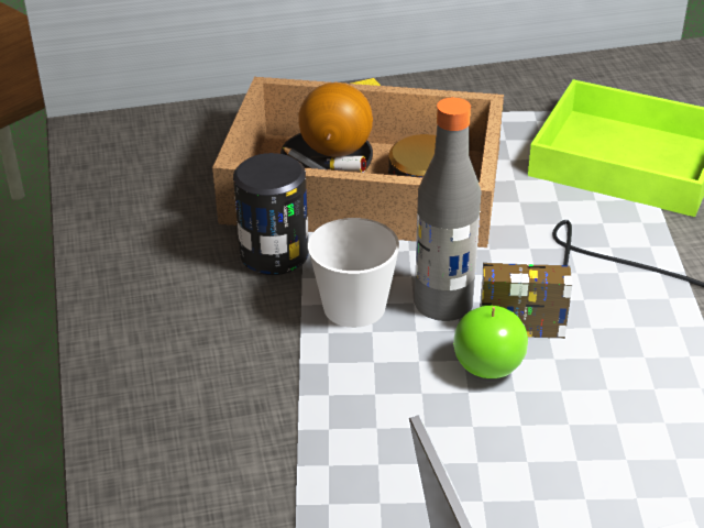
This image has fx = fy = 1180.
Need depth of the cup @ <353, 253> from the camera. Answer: 47.2 inches
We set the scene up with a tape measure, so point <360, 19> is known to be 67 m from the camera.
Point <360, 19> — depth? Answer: I think there's been a mix-up: it looks like 67.2 inches, not 67 m.
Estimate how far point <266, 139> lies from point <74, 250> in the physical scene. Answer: 11.5 inches
